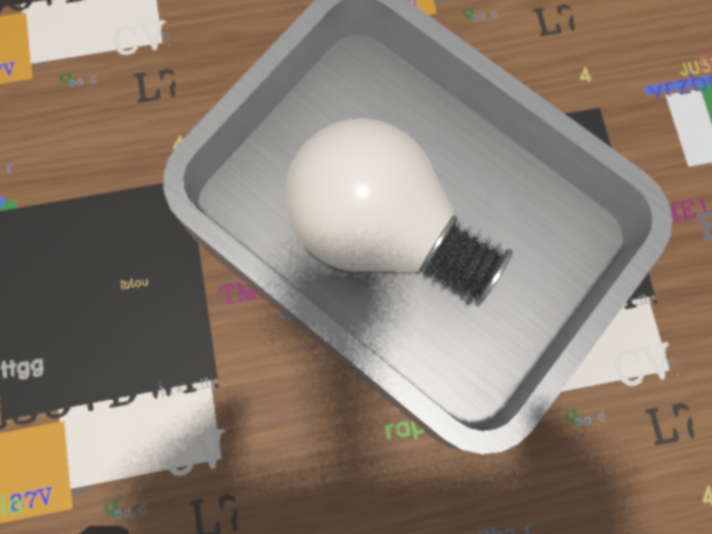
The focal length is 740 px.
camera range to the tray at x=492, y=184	312 mm
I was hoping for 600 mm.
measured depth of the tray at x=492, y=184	312 mm
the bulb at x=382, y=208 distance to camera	252 mm
